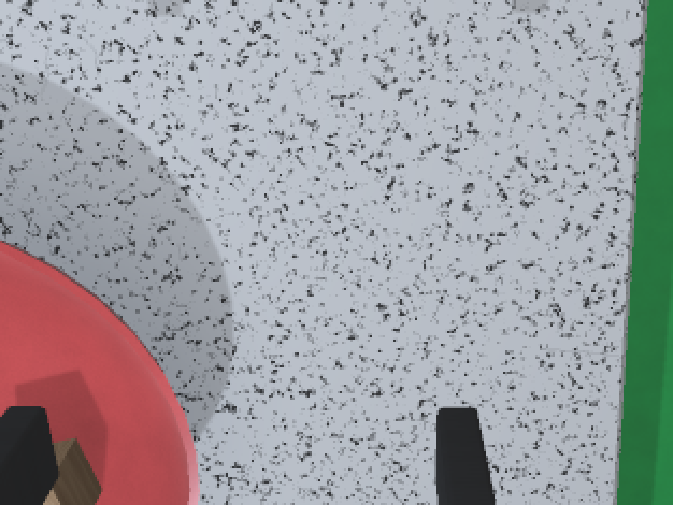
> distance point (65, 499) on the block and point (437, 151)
16.6 cm.
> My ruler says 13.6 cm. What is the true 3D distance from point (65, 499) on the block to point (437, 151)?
13.6 cm.
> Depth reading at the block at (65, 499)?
20.9 cm.
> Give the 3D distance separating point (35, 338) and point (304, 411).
7.7 cm.
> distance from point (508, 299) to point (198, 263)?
8.3 cm.
